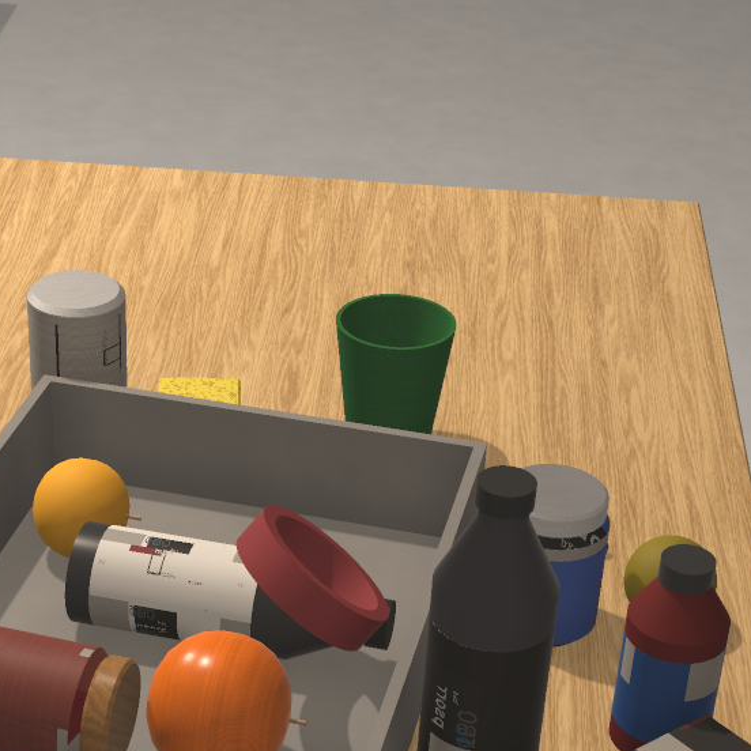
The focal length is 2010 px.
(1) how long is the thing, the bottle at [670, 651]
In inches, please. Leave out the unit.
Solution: 4
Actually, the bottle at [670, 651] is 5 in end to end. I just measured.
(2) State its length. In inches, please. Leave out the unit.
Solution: 5
